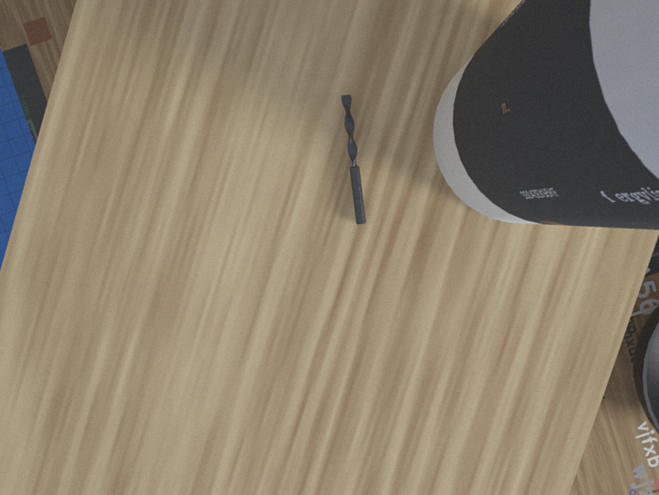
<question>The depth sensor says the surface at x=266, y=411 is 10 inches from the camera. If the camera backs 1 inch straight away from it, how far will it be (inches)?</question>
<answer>11 inches</answer>
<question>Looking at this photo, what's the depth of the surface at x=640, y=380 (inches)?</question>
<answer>Approx. 20.5 inches</answer>
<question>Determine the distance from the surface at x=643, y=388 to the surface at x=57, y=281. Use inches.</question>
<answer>Approx. 19.2 inches</answer>
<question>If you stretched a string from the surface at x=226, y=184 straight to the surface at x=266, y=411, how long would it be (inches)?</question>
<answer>Approx. 3.9 inches</answer>
